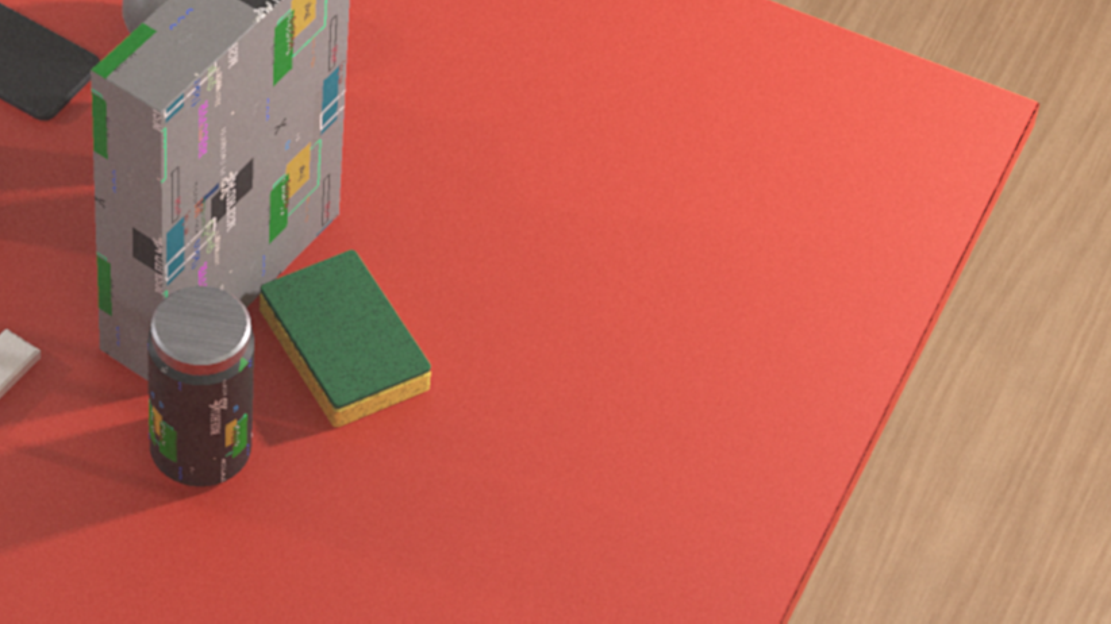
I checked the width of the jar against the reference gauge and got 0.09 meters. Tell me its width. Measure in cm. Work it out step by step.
True span ≈ 9.0 cm (as stated)
So the width is 9.0 cm.
